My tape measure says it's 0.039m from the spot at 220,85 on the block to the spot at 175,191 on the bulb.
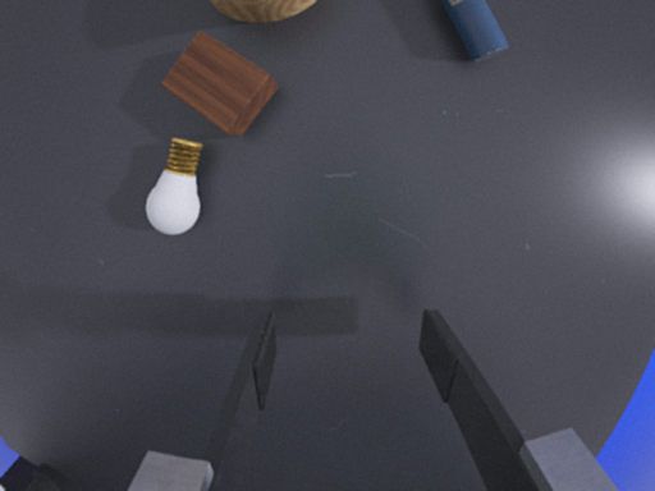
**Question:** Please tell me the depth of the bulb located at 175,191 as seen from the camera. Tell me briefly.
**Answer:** 0.103m.

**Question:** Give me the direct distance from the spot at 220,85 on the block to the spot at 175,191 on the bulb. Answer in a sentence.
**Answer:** It's 0.039m, as stated.

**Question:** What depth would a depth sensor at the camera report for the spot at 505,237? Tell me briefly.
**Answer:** 0.12m from the camera.

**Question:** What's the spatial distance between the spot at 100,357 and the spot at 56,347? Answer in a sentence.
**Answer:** I get 0.04m.

